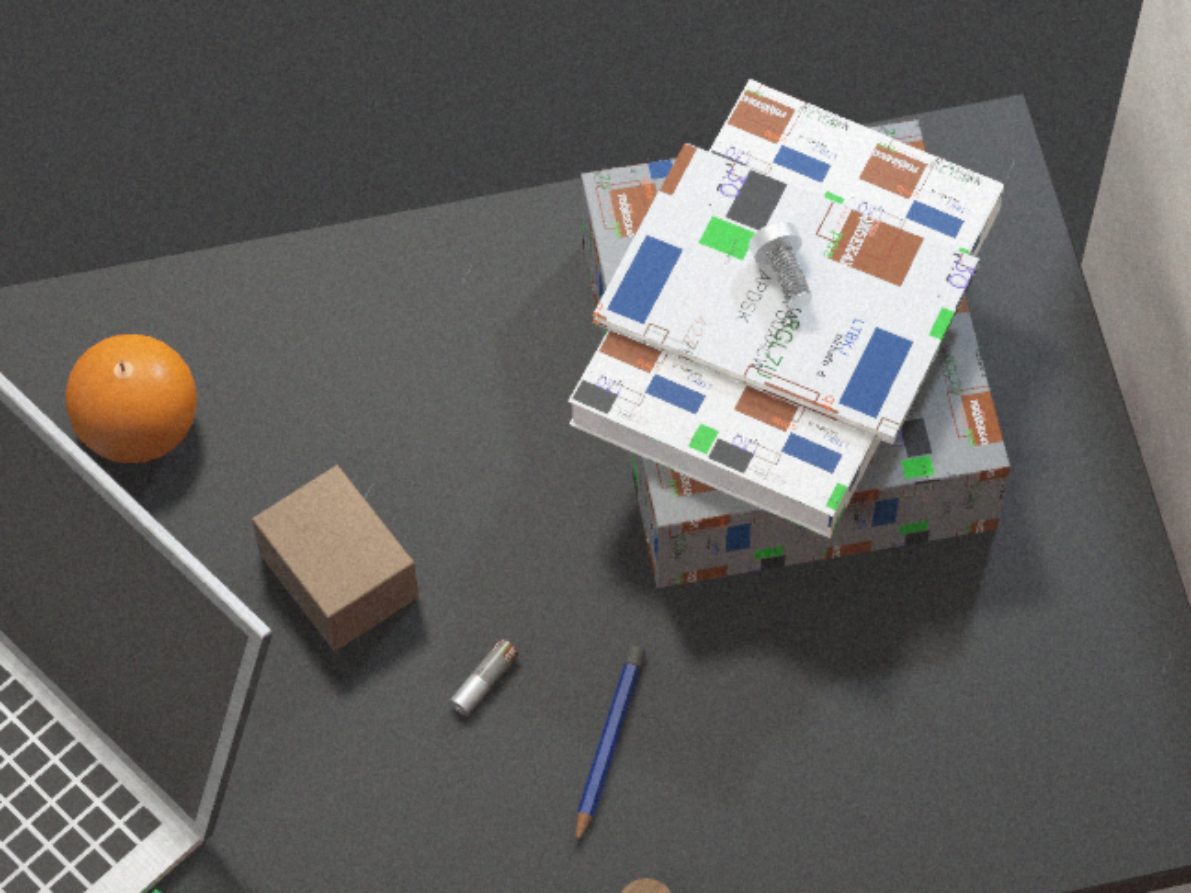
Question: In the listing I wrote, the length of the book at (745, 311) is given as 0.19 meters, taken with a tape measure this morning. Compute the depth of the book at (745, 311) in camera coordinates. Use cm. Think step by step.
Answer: Physical size = 19.0 cm (given)
Edges: (637, 231), (935, 351)
Size in the image = √((935 − 637)² + (351 − 231)²) = 321 px
Focal length ≈ 3430 px
Distance = focal length × physical size ÷ size in the image = 3430 × 19.0 ÷ 321 = 203.0 cm
